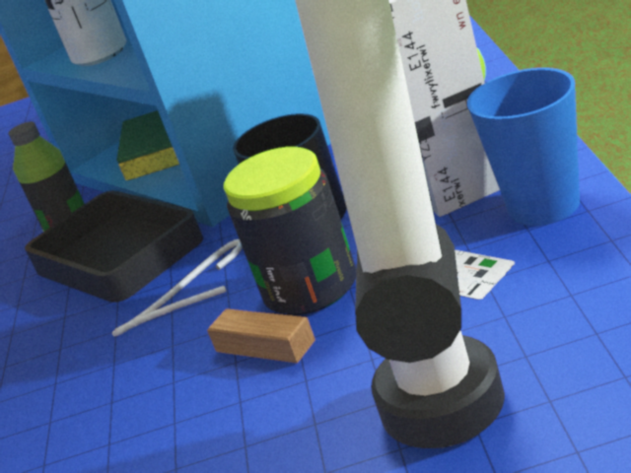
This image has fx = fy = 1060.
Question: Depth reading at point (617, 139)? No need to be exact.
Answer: 2.29 m, roughly.

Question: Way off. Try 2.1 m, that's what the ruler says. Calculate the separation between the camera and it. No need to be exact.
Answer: No need to estimate: it's 2.1 m.

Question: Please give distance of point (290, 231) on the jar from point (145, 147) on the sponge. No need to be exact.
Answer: It comes to 0.36 m.

